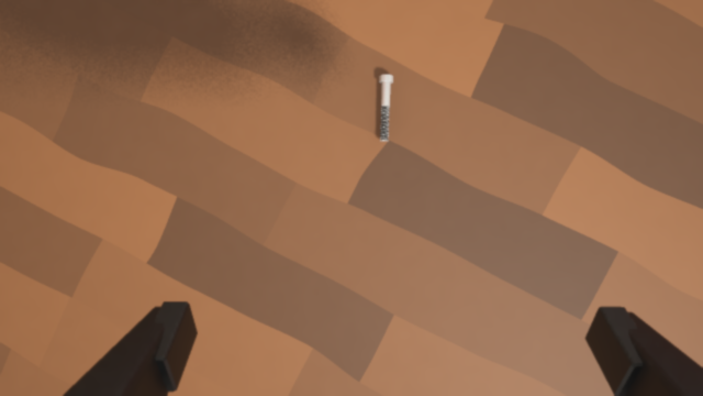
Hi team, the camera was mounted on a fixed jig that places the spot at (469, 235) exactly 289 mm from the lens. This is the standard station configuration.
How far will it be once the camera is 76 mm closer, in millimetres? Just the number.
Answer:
213
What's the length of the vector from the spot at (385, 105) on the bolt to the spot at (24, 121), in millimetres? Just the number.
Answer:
248
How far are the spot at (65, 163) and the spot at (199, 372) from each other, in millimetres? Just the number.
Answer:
170
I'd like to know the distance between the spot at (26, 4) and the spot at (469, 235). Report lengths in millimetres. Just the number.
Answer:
338
